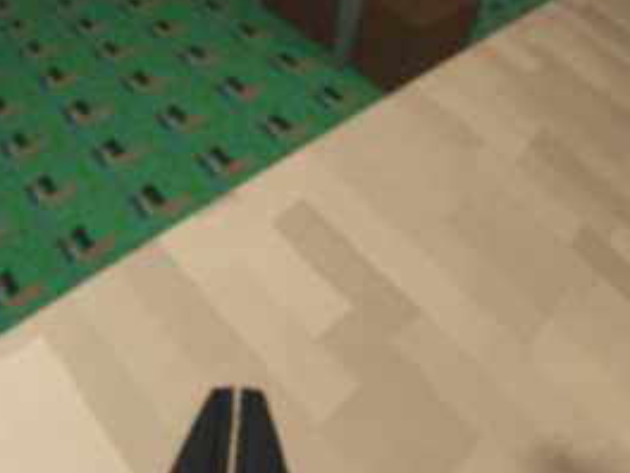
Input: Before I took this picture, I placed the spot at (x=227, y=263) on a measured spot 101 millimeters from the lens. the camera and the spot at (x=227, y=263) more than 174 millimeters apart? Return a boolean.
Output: False
